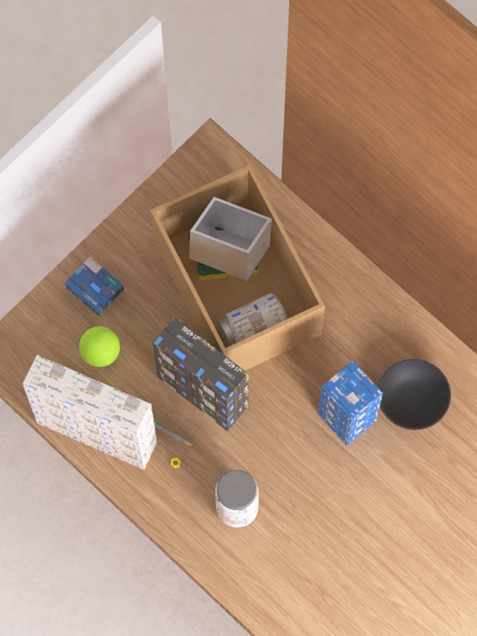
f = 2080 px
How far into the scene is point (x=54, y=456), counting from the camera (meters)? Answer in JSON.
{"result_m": 4.71}
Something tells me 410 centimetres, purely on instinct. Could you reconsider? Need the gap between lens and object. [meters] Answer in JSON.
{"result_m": 4.71}
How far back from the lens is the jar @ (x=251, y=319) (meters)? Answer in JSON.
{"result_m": 3.79}
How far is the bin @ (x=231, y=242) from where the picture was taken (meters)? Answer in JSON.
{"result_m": 3.77}
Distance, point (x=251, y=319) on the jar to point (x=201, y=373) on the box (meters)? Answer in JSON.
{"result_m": 0.23}
